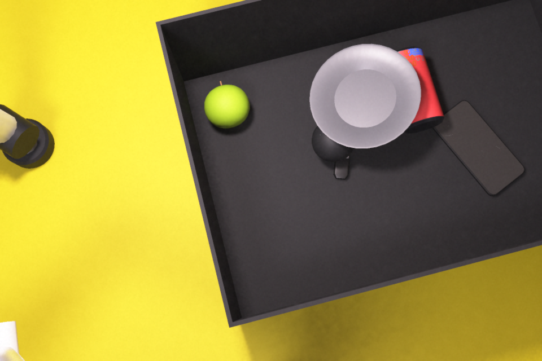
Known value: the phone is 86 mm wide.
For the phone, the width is 86 mm.
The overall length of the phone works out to 177 mm.
